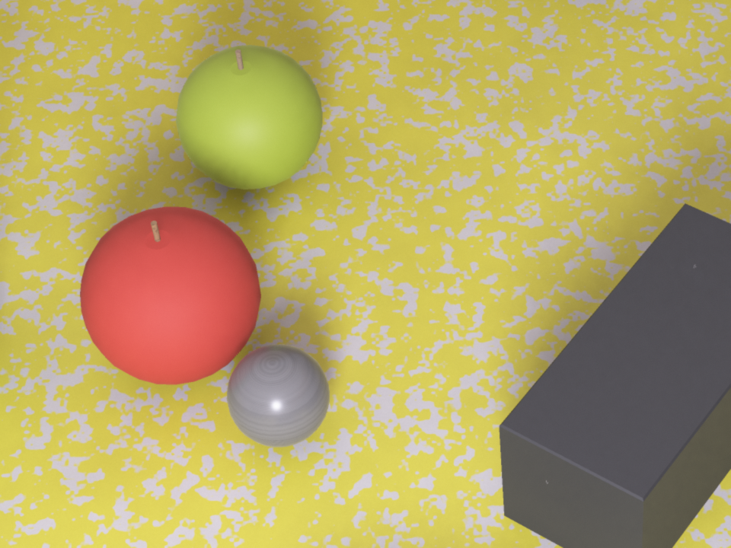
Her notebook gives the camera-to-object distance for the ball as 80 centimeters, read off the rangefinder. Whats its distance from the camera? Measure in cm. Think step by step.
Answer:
Distance from the camera = 80.0 cm (your figure)
Answer: 80.0 cm
